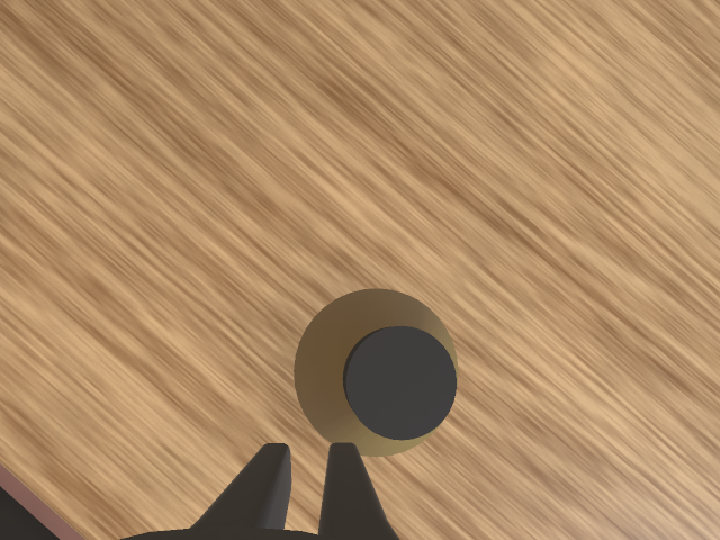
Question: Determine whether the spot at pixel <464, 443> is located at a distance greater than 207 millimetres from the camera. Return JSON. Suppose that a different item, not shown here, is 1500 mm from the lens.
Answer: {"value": true}

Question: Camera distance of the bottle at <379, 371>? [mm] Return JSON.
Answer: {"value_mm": 142}

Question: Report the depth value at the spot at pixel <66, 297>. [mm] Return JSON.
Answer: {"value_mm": 292}

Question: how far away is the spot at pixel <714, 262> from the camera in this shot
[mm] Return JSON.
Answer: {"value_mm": 333}

